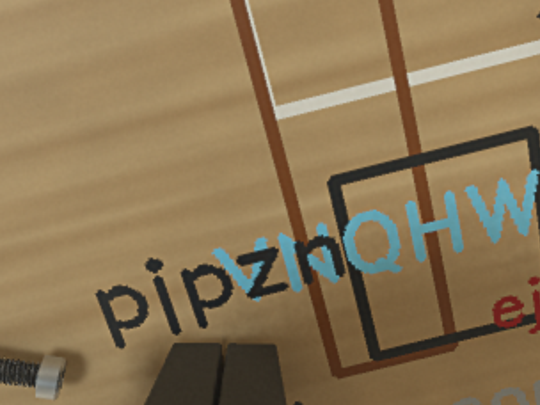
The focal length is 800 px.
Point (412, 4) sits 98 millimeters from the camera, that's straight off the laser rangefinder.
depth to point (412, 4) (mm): 98
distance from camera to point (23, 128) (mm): 103
